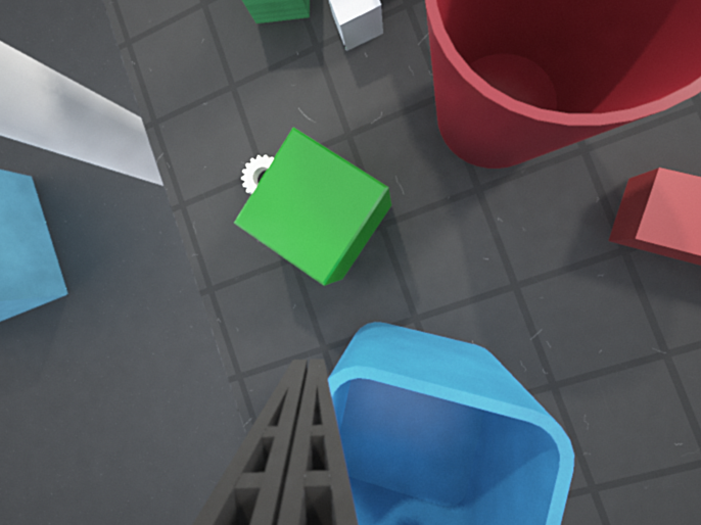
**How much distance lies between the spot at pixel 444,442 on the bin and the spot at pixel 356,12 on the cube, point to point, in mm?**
235 mm

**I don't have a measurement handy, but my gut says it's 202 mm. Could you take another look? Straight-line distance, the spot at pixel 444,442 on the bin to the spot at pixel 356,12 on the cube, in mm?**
235 mm

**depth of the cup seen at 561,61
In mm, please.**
171 mm

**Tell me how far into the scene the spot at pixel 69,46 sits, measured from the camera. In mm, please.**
1096 mm

